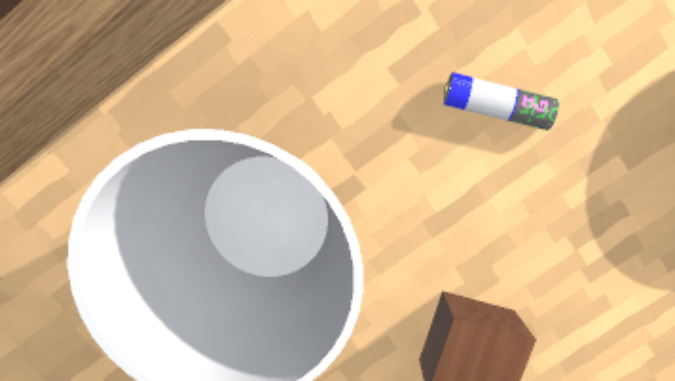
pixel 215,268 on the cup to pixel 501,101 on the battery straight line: 0.15 m
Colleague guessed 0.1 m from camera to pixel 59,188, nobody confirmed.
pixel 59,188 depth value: 0.29 m
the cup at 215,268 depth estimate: 0.28 m
